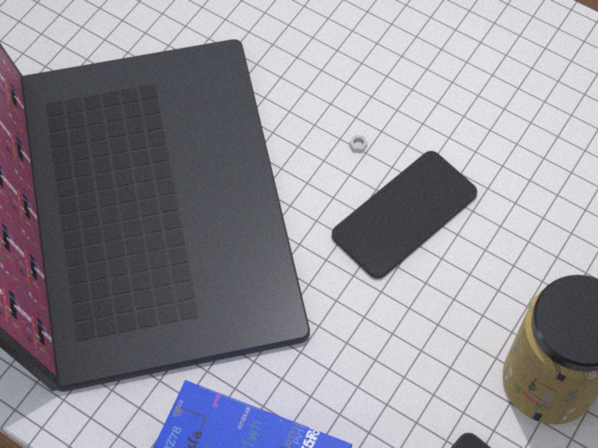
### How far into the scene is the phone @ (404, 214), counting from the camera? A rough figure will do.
1.07 m

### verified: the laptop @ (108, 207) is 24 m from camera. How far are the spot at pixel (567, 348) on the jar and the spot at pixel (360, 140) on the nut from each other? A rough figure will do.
0.34 m

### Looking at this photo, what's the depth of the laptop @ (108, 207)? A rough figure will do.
It looks closer to 1.07 m, so I'd double-check that 24 m.

